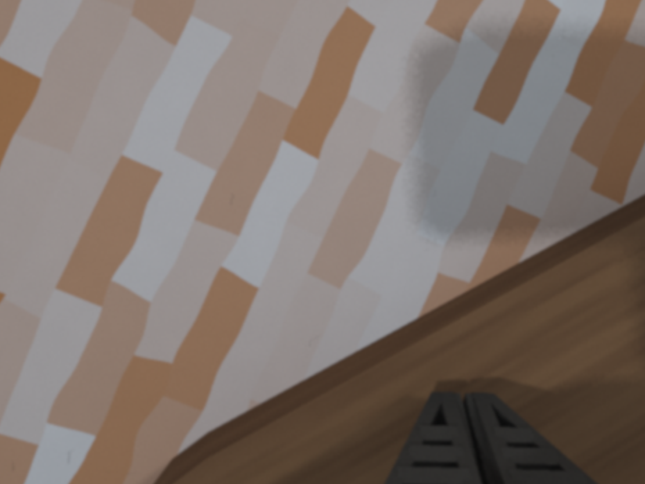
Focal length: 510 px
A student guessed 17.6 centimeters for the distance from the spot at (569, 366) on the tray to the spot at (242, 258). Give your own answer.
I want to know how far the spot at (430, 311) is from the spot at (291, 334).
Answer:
3.6 centimeters.
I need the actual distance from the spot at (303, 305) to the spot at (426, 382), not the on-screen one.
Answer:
3.7 centimeters.
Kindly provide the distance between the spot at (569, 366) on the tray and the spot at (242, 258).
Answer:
9.2 centimeters.
